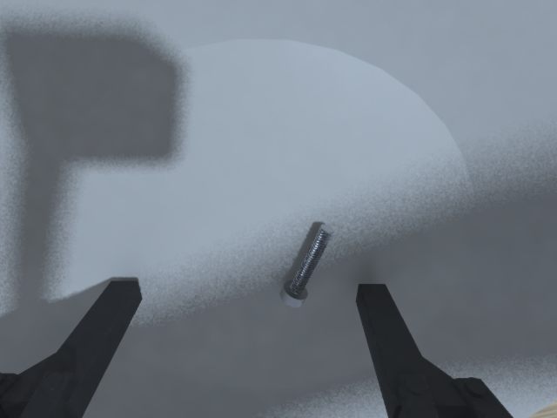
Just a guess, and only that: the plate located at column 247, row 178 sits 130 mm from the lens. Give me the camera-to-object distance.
103 mm.

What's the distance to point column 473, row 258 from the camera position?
120 mm.

